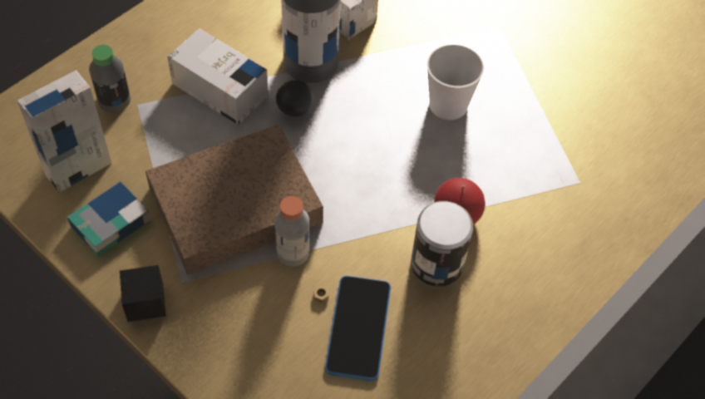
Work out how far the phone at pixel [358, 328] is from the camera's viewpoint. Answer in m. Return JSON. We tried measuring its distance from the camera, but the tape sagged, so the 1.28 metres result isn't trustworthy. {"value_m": 1.35}
